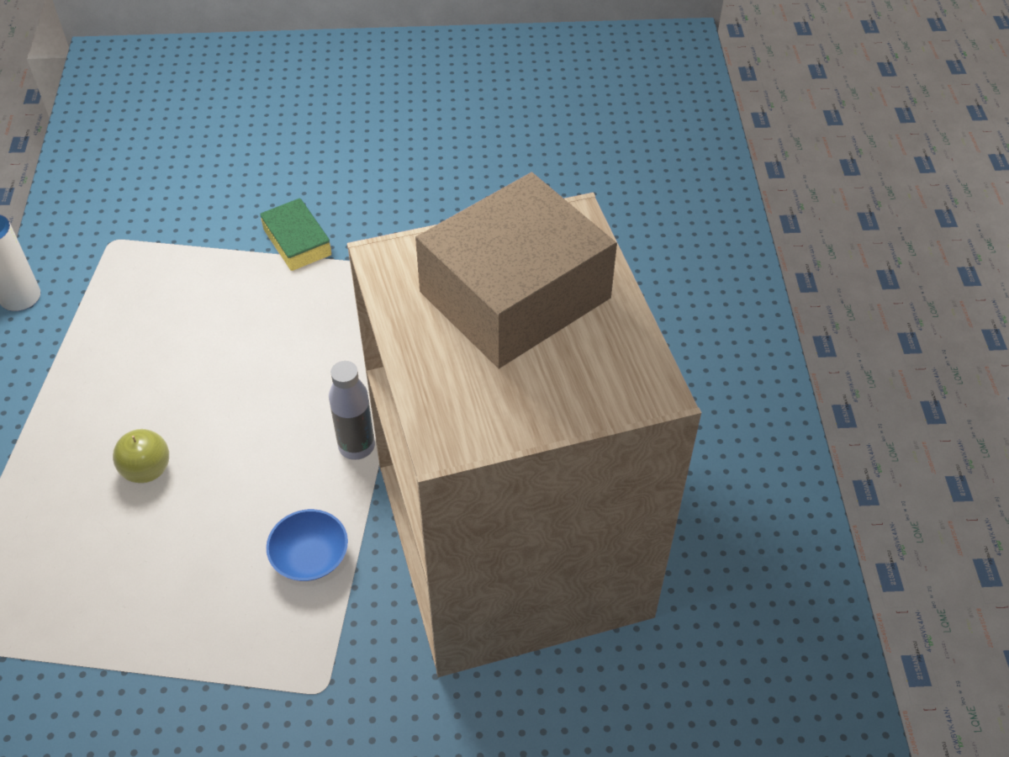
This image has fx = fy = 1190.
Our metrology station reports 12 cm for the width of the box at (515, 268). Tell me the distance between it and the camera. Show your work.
Actual size = 12.0 cm (from the question)
Endpoints: (441, 312), (588, 219)
Size in the image = sqrt((588 - 441)**2 + (312 - 219)**2) = 174 px
Depth = focal length * actual size / size in the image = 1190 * 12.0 / 174 = 82.1 cm
